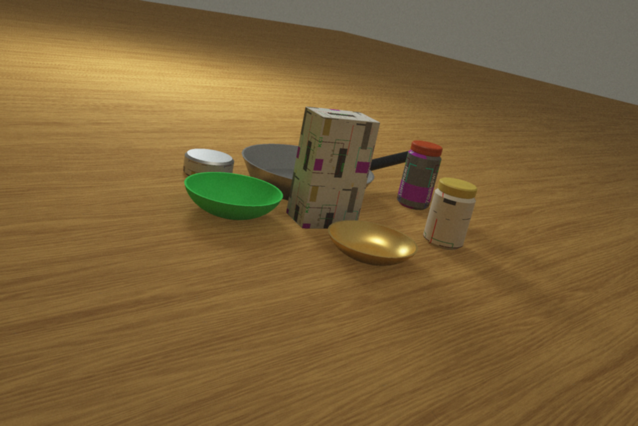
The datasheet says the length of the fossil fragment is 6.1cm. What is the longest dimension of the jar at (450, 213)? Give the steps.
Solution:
Depth ≈ 93.9 cm
Endpoints: (440, 248), (459, 179)
Span in the image = √((459 - 440)² + (248 - 179)²) = 72 px
Focal length ≈ 610 px
Physical span = depth · span in the image / focal length = 93.9 · 72 / 610 = 11.1 cm
